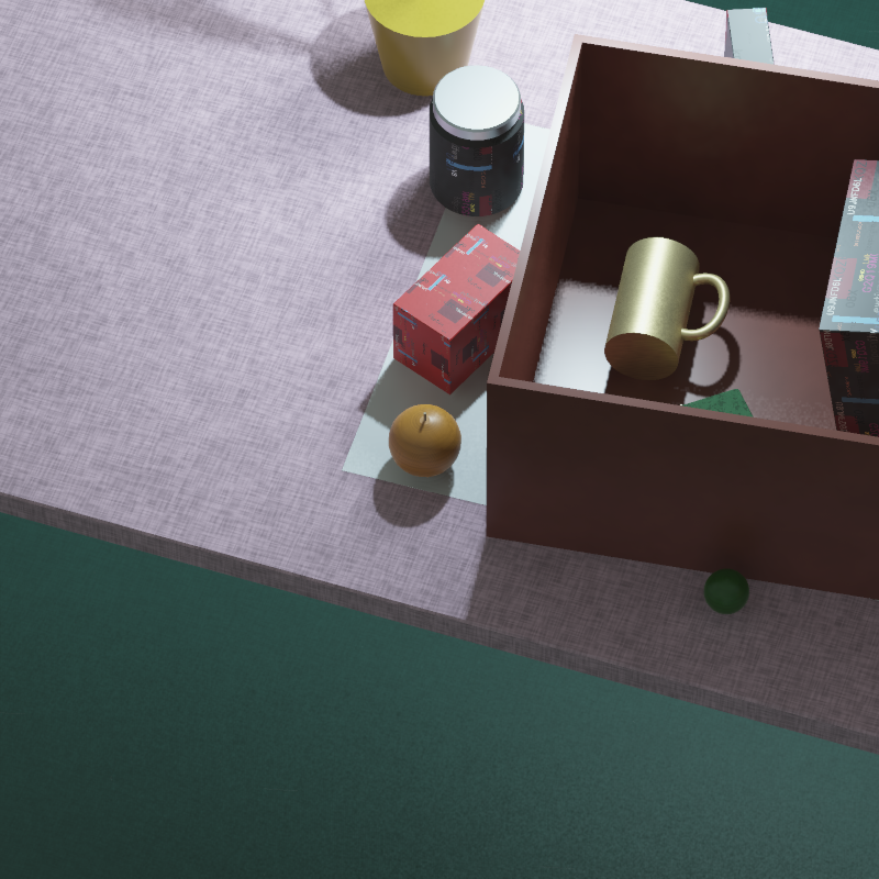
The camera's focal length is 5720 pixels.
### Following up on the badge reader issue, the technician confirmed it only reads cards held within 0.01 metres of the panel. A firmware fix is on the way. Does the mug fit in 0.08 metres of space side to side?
no

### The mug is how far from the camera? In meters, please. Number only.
5.09

